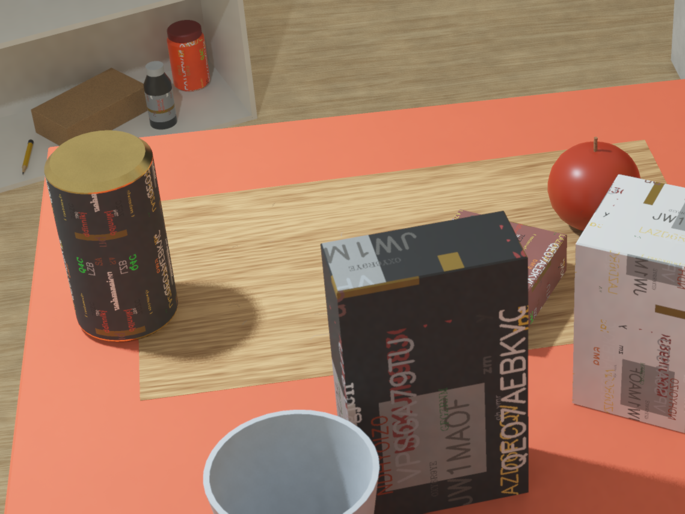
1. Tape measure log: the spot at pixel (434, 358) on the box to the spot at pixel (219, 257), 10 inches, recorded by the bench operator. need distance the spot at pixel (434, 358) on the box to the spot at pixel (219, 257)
I get 10 inches.
